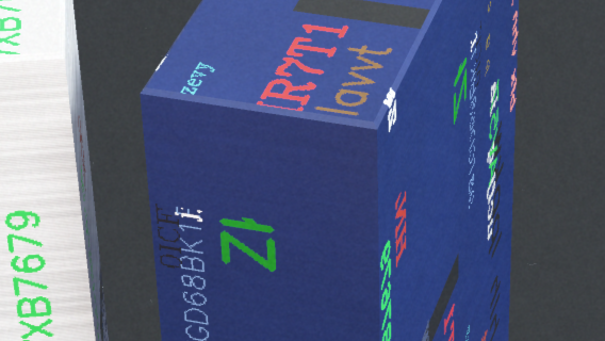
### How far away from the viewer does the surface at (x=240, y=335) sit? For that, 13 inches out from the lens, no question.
13 inches.

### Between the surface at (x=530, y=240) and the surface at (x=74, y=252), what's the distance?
59.9 inches.

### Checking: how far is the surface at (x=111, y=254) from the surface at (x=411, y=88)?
60.4 inches.

